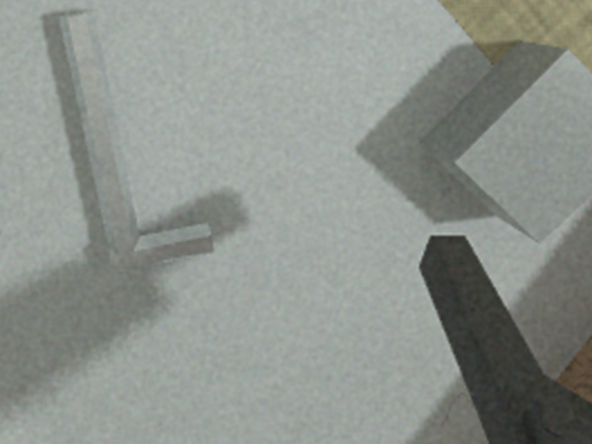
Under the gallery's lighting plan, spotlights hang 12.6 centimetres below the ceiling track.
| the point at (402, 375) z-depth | 22 centimetres |
